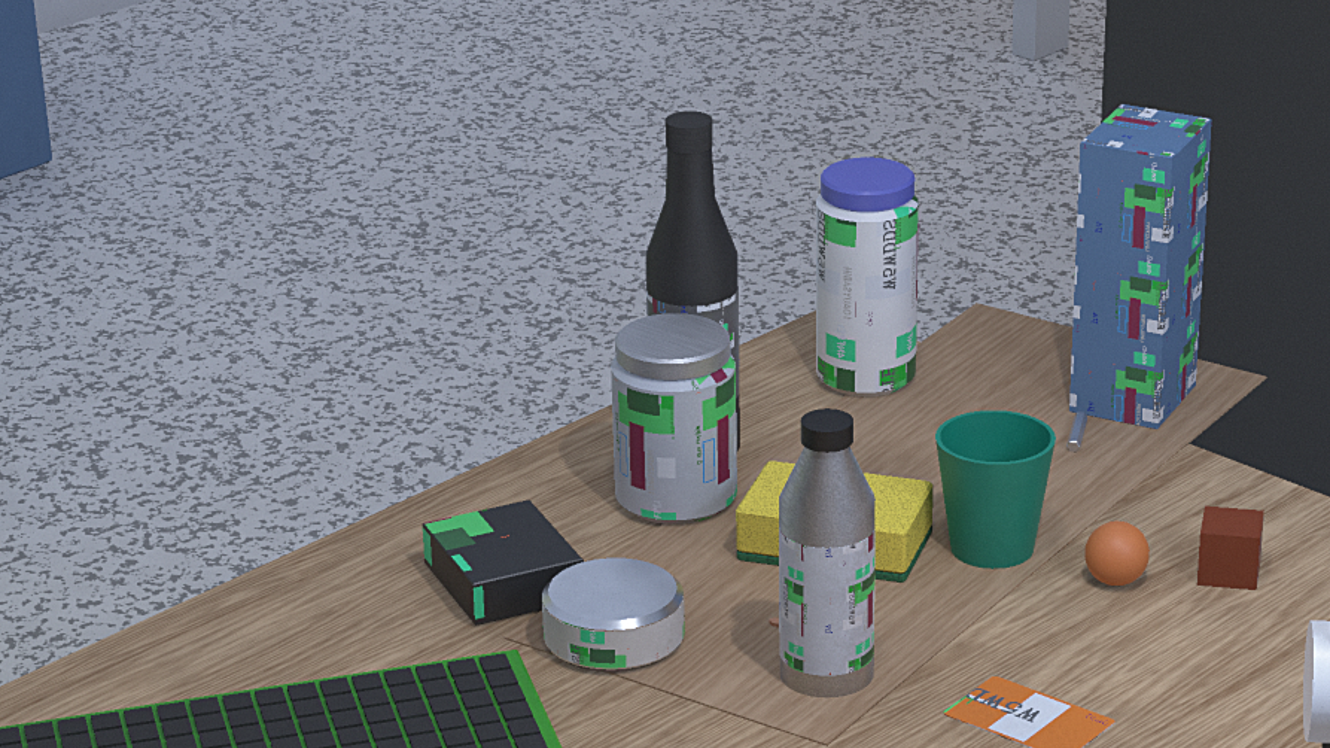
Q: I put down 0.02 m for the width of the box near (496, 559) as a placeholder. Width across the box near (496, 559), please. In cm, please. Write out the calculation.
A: Distance from the camera ≈ 214.6 cm
Edges: (437, 576), (571, 547)
Size in the image = √((571 − 437)² + (576 − 547)²) = 137 px
Focal length ≈ 3490 px
Actual size = distance from the camera × size in the image ÷ focal length = 214.6 × 137 ÷ 3490 = 8.4 cm
